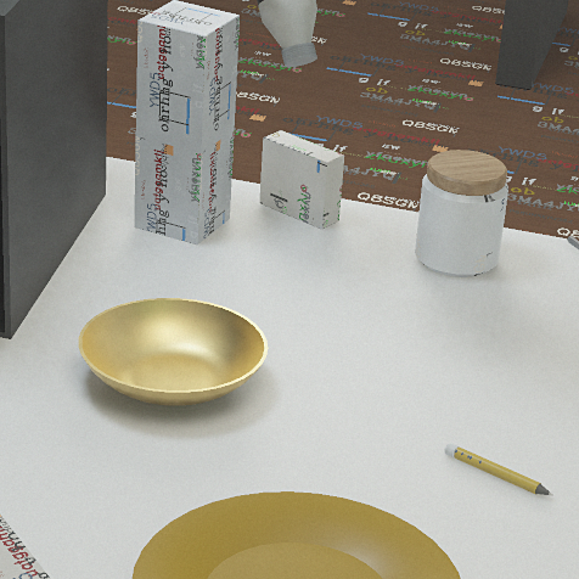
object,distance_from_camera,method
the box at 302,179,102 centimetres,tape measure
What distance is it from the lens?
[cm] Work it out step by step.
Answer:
Depth ~ 102.0 cm (from the question)
No estimate is needed, so the answer is 102.0 cm.
